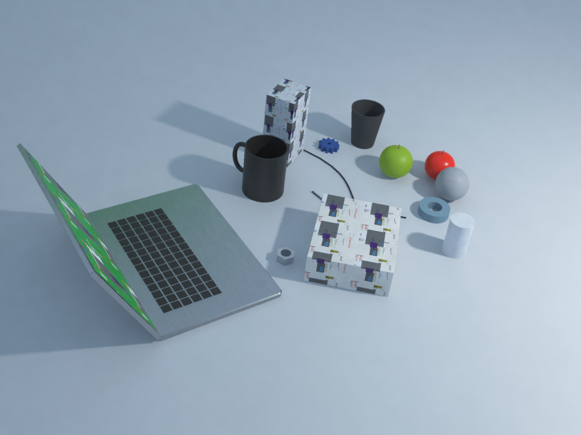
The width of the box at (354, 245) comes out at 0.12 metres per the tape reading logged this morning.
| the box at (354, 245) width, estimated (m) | 0.12 |
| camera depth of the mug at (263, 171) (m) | 1.22 |
